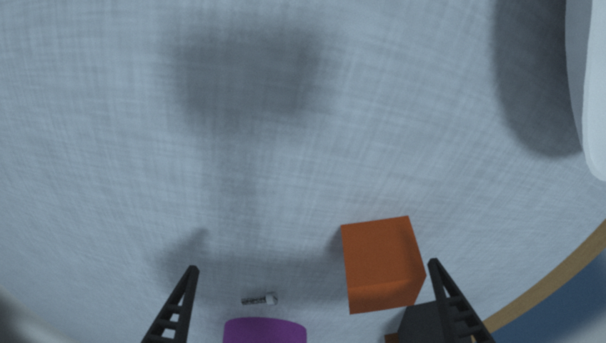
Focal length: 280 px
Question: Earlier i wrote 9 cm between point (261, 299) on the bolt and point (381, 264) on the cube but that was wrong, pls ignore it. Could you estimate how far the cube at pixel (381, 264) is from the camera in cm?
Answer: 13cm

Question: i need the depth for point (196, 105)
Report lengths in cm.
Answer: 10.5cm

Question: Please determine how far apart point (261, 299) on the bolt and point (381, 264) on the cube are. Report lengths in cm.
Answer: 12.1cm

